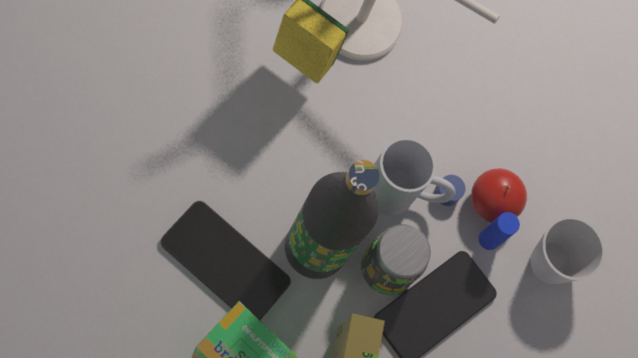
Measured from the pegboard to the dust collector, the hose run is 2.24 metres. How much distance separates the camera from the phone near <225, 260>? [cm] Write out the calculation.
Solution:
True size ≈ 14.9 cm
Opposite edges: (177, 220), (274, 304)
Size in the image = √((274 − 177)² + (304 − 220)²) = 128 px
Focal length ≈ 1150 px
Distance = focal length × true size / size in the image = 1150 × 14.9 / 128 = 133.9 cm
